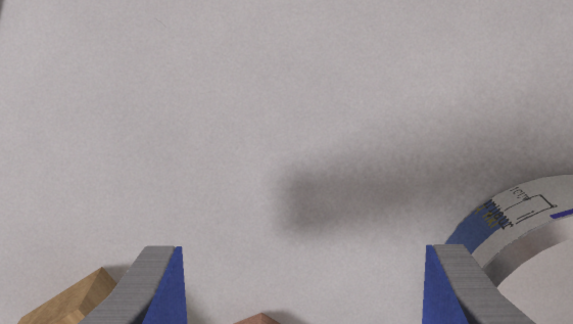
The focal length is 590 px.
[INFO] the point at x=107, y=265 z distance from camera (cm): 19.8
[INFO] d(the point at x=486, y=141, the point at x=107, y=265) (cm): 13
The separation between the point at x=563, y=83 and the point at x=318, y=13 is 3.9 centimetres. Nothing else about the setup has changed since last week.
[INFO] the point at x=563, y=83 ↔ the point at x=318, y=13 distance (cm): 3.9
